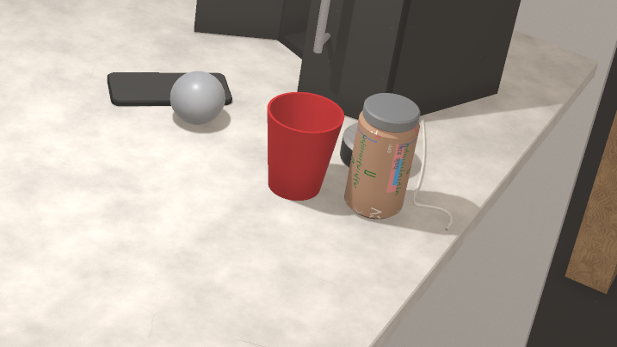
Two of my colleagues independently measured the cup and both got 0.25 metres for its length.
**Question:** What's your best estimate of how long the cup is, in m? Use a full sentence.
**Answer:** The longest visible dimension of the cup is 0.25 metres.

